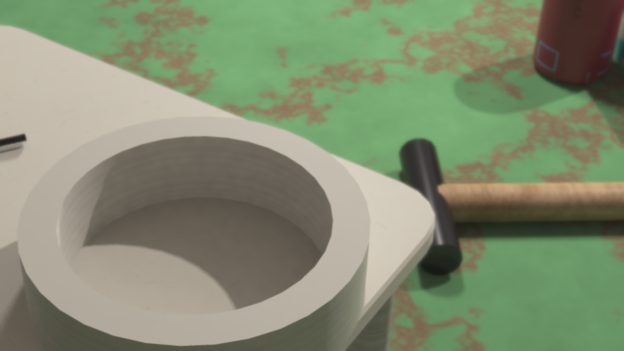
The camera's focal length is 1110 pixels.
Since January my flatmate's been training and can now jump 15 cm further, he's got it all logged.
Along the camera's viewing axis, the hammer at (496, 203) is 72 cm out.
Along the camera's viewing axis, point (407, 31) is 93 cm out.
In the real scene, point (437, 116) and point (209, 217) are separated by 51 cm, point to point.
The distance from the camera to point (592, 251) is 72 cm.
